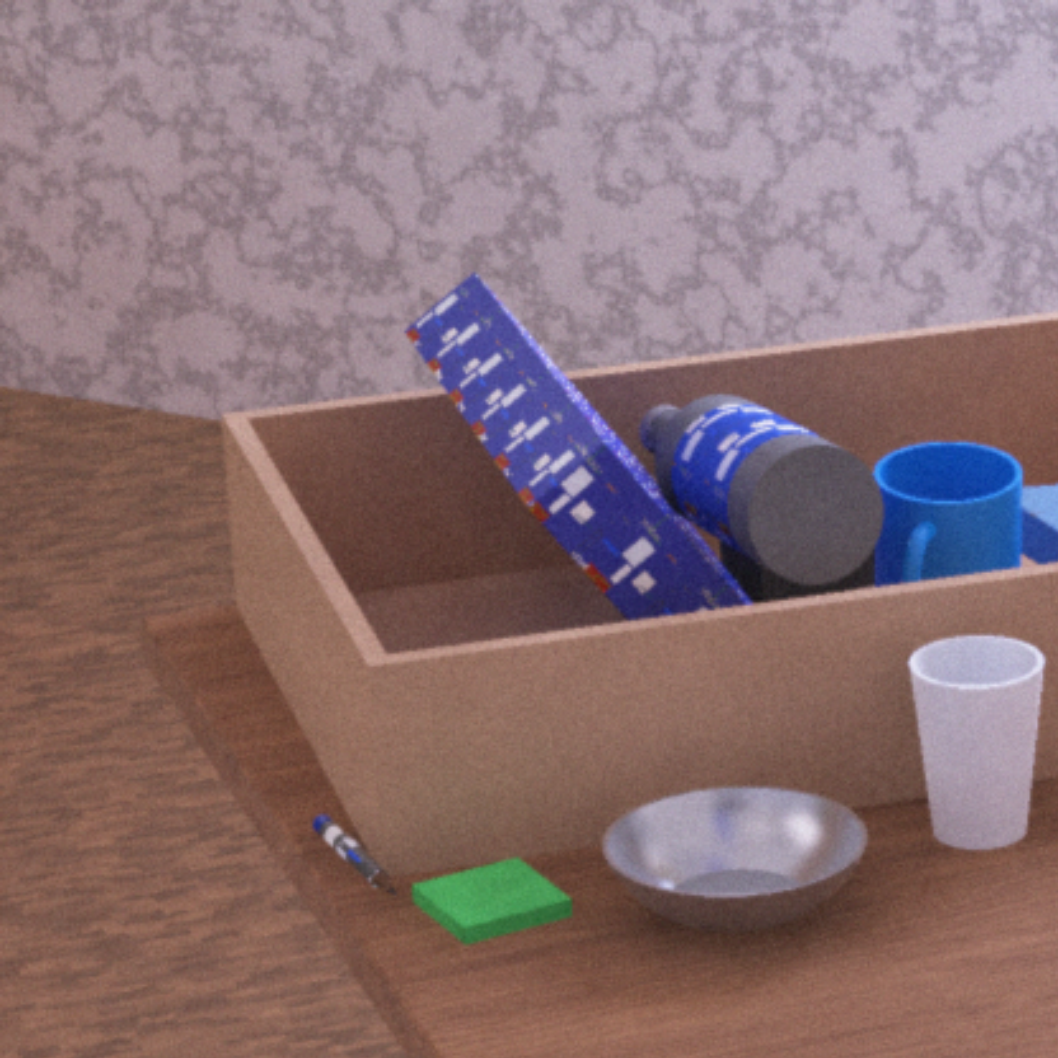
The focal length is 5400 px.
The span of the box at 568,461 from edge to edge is 0.06 m.
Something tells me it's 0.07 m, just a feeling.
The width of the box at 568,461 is 0.06 m.
